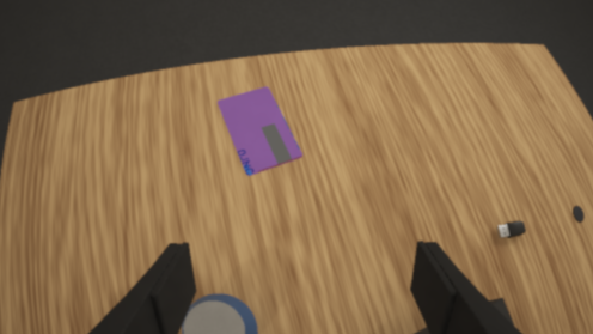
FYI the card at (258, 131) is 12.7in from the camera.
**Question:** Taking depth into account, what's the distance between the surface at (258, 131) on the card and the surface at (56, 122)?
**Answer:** 8.3in.

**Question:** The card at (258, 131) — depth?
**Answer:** 12.7in.

